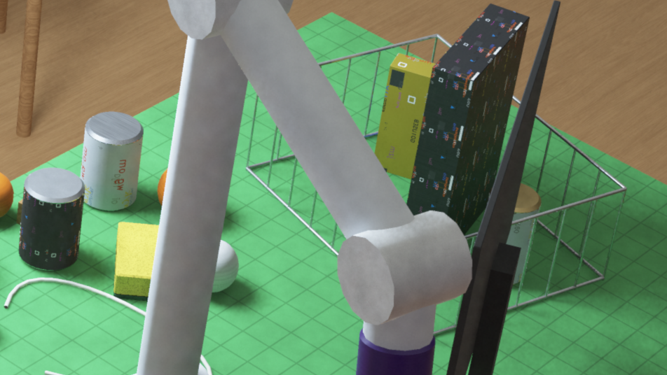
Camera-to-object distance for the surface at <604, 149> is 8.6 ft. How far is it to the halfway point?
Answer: 4.3 ft
